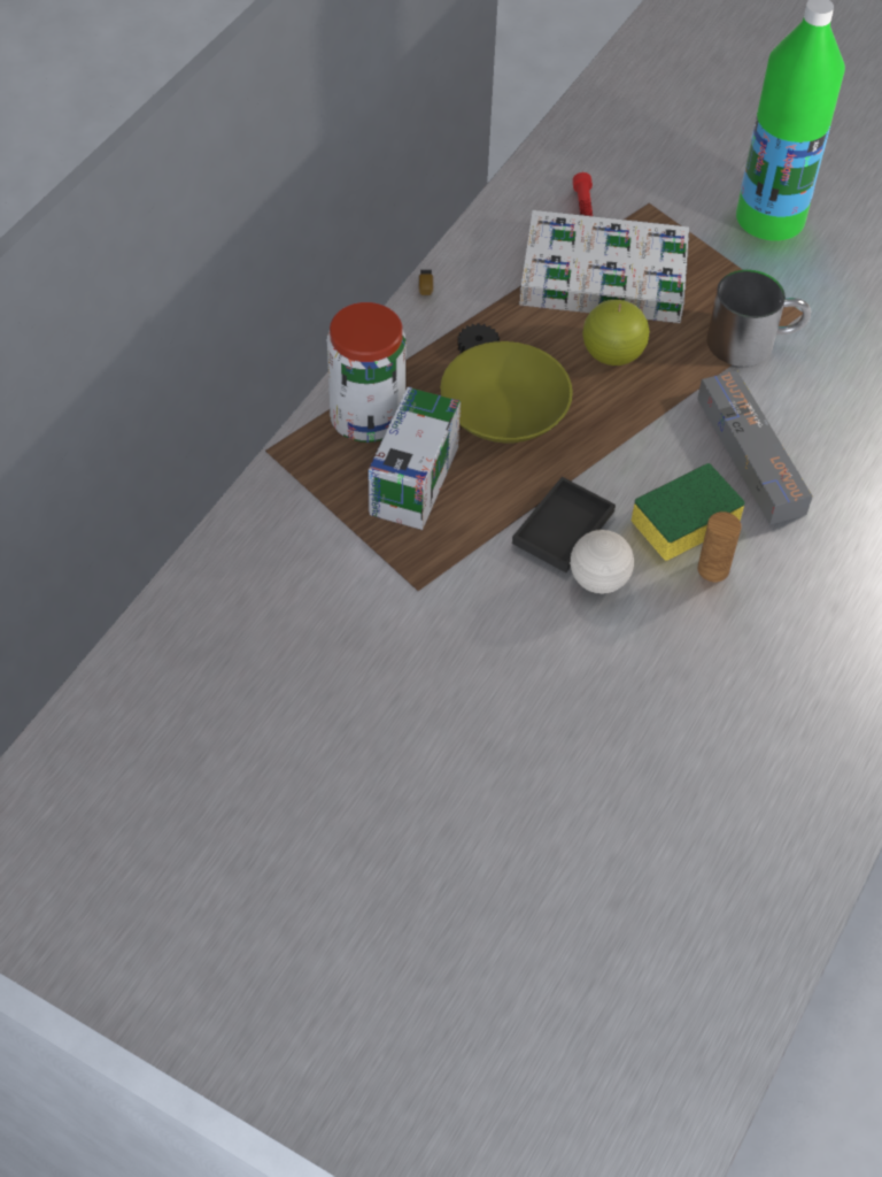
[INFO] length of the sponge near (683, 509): 11 cm
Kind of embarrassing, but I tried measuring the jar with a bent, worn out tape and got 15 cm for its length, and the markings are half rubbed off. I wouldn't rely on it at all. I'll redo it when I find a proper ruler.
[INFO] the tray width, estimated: 6 cm
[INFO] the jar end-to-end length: 16 cm
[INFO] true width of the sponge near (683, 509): 7 cm
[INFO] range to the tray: 187 cm
